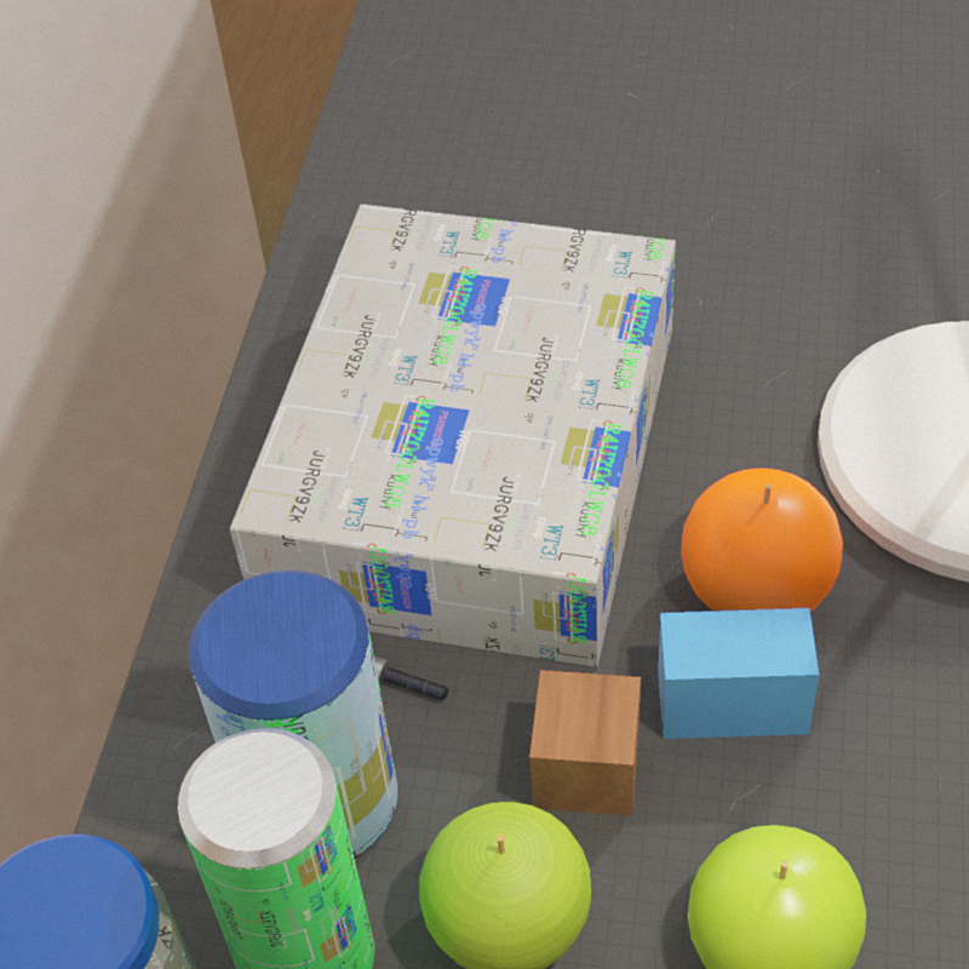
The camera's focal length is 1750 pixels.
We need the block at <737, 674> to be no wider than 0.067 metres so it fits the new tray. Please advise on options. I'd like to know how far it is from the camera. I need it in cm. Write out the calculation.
Real size ≈ 6.5 cm
Edge pixels: (658, 676), (818, 670)
Size in the image = sqrt((818 - 658)^2 + (676 - 670)^2) = 160 px
Depth = focal length * real size / size in the image = 1750 * 6.5 / 160 = 71.1 cm
